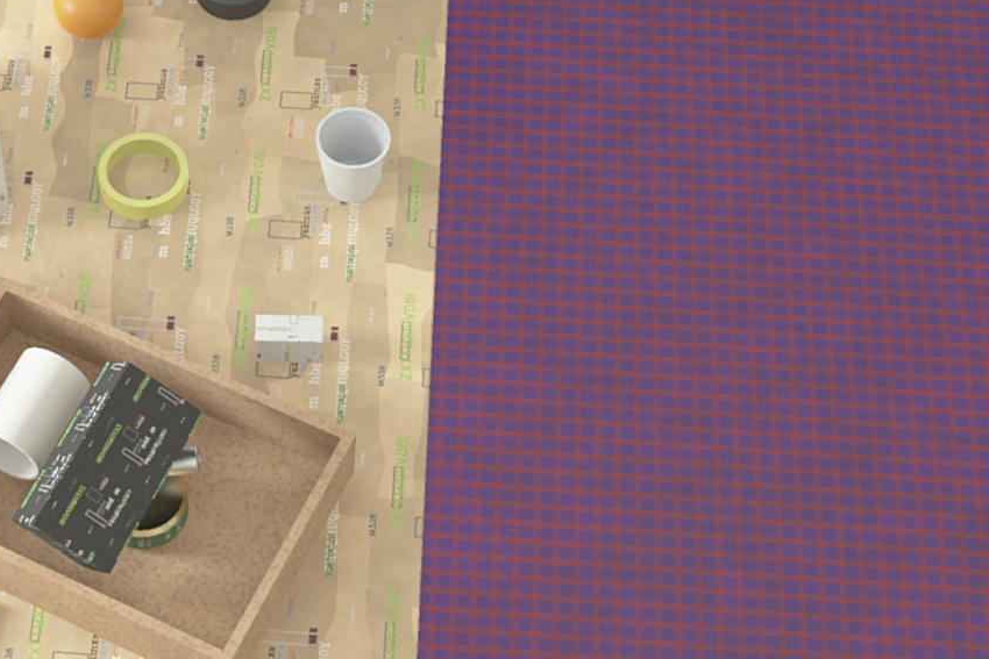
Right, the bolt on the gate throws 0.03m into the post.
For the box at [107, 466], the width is 0.1m.
